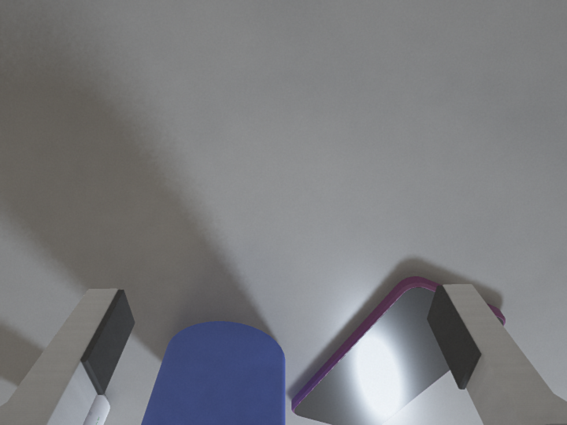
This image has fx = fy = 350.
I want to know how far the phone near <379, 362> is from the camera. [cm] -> About 22.7 centimeters
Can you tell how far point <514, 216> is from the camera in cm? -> About 17.5 centimeters
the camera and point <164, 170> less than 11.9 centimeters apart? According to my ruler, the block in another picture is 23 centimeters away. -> No
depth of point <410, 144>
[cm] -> About 15.4 centimeters
